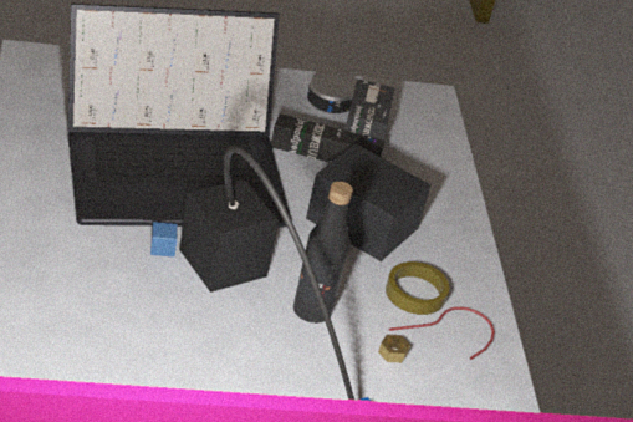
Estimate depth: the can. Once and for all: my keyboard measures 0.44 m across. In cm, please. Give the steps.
Real size: about 7.7 cm
Endpoints: (308, 87), (350, 98)
Size in pixels = sqrt((350 - 308)^2 + (98 - 87)^2) = 43 px
Focal length: about 1350 px
Depth = focal length * real size / size in pixels = 1350 * 7.7 / 43 = 241.7 cm
